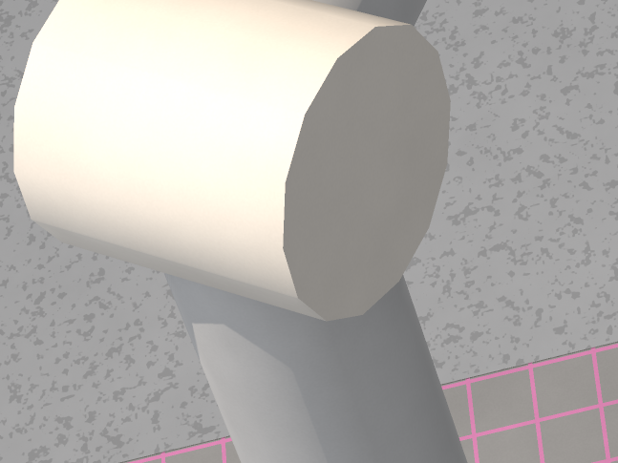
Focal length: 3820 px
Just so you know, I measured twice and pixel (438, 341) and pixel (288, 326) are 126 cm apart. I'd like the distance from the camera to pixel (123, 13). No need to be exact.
79 cm

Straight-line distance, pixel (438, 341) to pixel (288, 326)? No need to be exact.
126 cm

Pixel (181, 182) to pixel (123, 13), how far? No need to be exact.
4 cm

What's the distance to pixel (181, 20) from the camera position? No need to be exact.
78 cm

